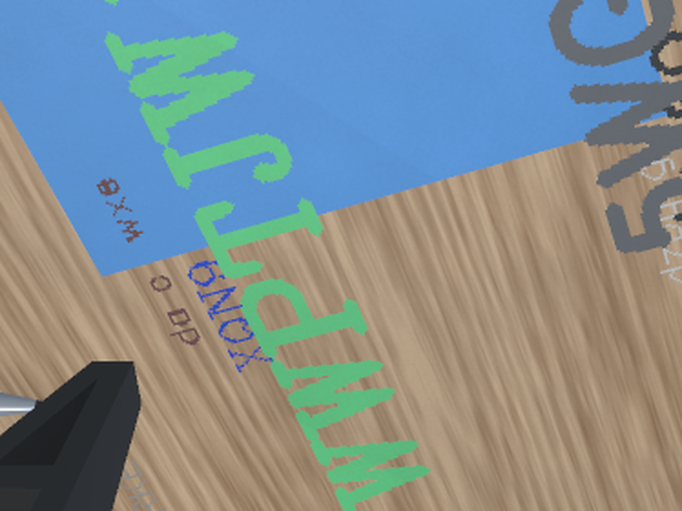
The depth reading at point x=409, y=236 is 9.7 inches.
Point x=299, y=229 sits 9.8 inches from the camera.
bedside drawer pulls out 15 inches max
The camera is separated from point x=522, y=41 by 8.7 inches.
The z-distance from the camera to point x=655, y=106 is 8.9 inches.
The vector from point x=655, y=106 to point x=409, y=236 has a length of 2.3 inches.
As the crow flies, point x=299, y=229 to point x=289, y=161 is 0.7 inches.
